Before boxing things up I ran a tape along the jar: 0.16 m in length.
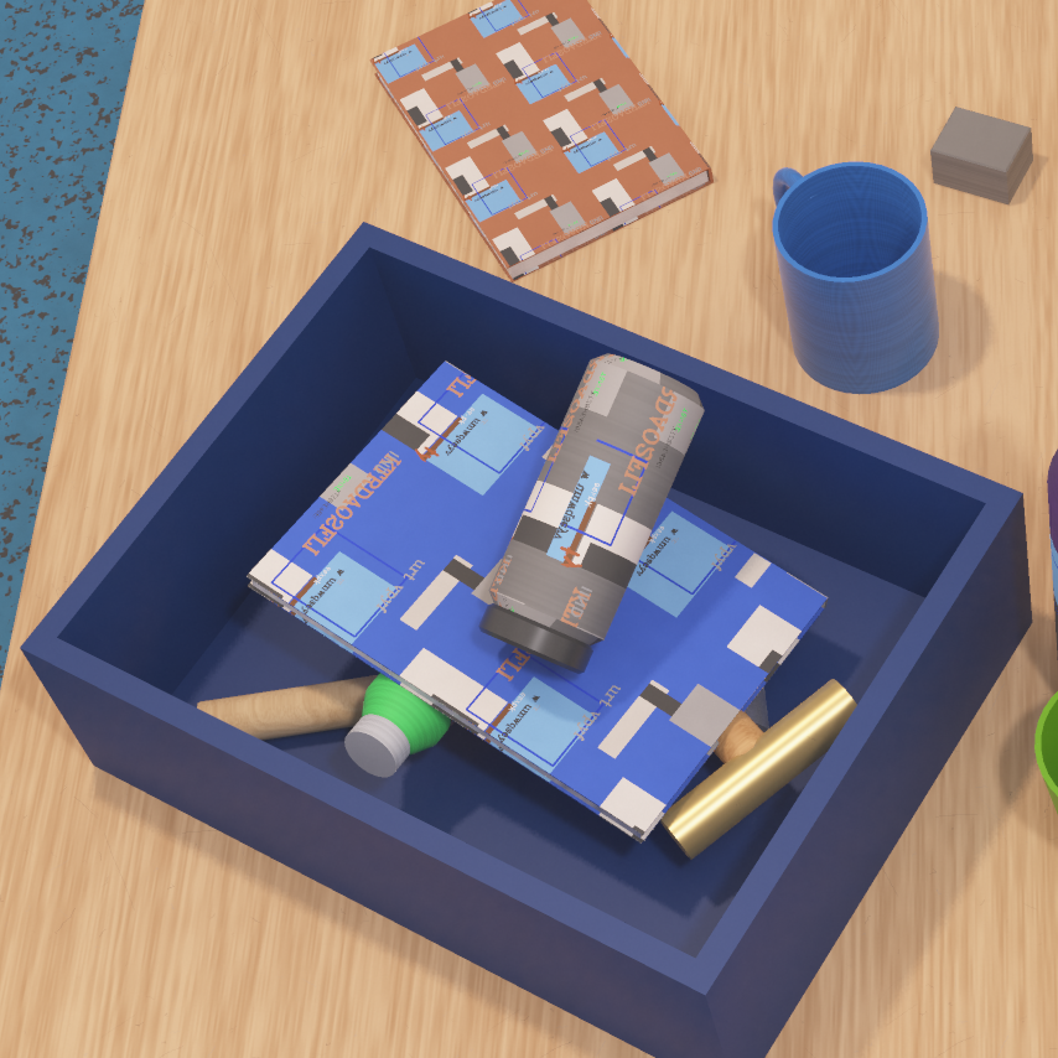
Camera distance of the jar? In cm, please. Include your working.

Real size ~ 16.0 cm (as stated)
Edge pixels: (530, 651), (654, 369)
Size in pixels = sqrt((654 - 530)**2 + (651 - 369)**2) = 308 px
Focal length ~ 2910 px
Distance = focal length * real size / size in pixels = 2910 * 16.0 / 308 = 151.2 cm
